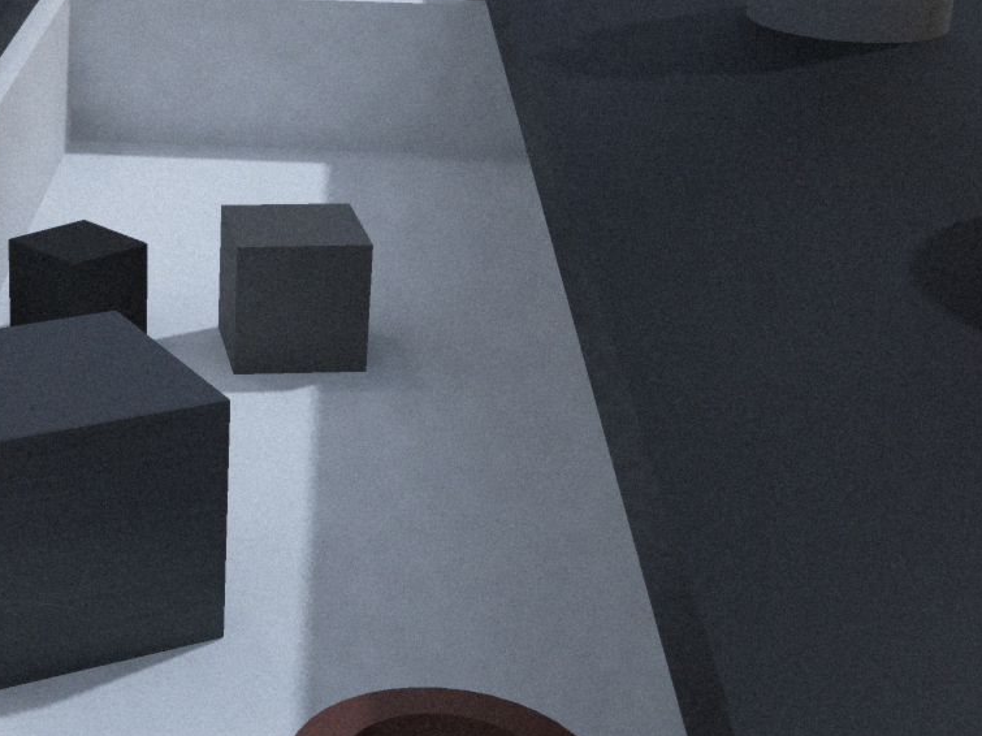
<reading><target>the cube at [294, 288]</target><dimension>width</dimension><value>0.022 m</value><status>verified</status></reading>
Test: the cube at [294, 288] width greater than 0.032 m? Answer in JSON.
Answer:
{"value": false}
